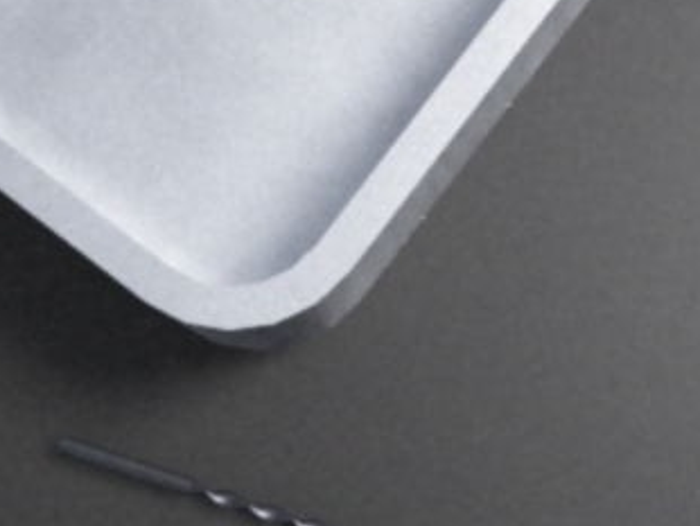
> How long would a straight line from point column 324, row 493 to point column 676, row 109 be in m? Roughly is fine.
0.09m.
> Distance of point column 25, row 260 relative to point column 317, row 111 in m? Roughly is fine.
0.06m.
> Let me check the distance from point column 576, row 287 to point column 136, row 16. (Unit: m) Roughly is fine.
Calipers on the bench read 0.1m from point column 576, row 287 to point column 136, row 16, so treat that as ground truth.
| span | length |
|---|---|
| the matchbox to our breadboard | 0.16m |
0.1m.
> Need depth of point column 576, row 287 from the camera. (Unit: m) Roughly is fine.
0.21m.
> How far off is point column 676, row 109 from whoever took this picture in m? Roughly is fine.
0.21m.
